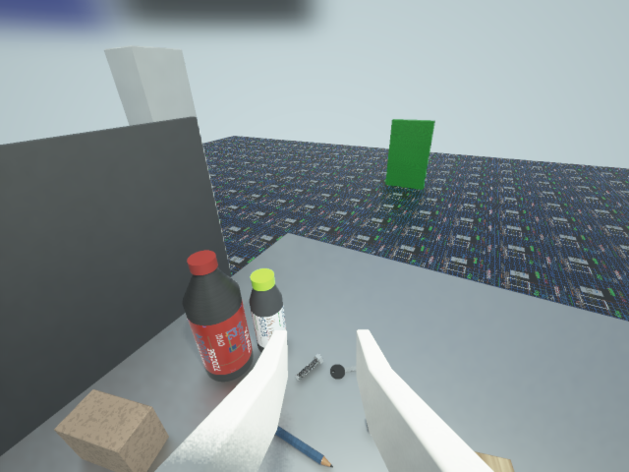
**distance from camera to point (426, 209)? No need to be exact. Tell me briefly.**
It's about 244 centimetres away.

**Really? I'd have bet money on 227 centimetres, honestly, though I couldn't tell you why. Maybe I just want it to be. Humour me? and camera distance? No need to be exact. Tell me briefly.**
I'd say 244 centimetres.

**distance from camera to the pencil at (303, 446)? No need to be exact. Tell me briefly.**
It's roughly 29 centimetres from the lens.

